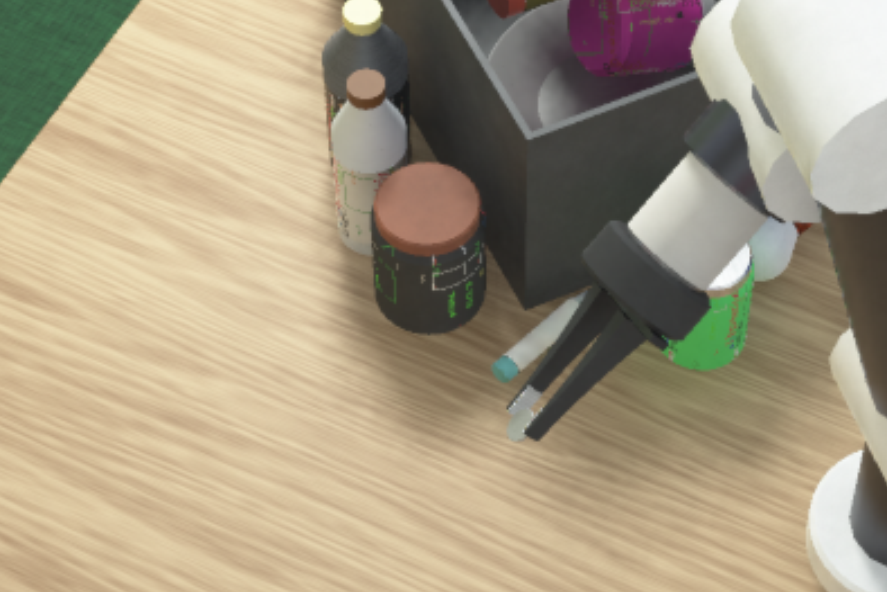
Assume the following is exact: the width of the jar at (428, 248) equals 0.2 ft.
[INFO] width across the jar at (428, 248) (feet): 0.2
